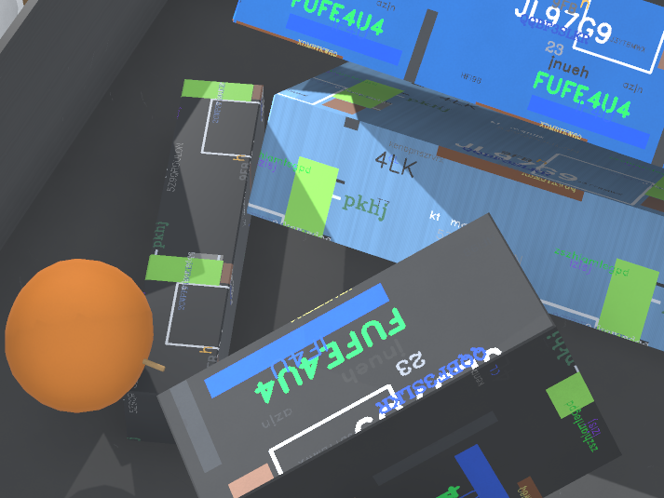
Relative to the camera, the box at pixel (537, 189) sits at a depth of 1.048 m.
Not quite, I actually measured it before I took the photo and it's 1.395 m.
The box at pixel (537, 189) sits 1.395 m from the camera.
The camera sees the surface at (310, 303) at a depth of 1.562 m.
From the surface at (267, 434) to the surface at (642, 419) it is 0.327 m.
